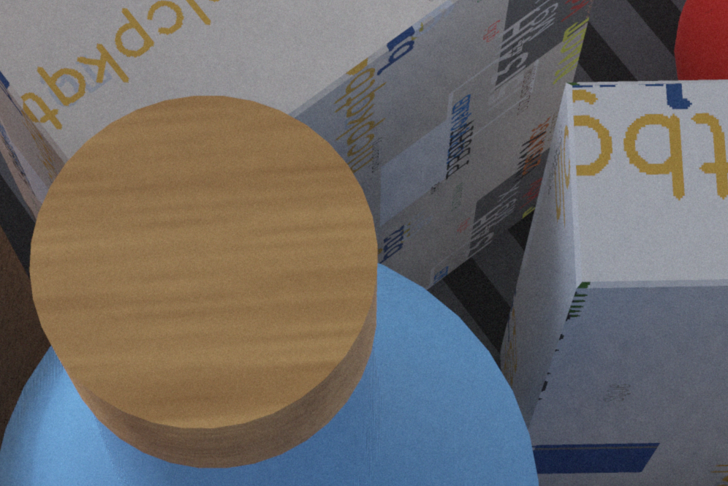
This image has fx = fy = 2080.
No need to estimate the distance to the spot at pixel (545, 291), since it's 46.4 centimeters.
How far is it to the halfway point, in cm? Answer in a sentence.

Going by the figure you gave, it's 23.2 cm.

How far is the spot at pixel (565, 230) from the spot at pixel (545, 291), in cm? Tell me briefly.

Straight line: 4.8 cm.

